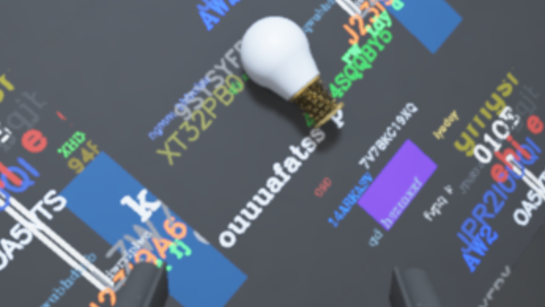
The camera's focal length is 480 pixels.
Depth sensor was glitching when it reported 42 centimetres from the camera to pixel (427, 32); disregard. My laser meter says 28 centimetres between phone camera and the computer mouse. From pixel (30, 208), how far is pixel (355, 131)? 21.3 centimetres
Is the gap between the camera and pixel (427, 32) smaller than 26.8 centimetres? No
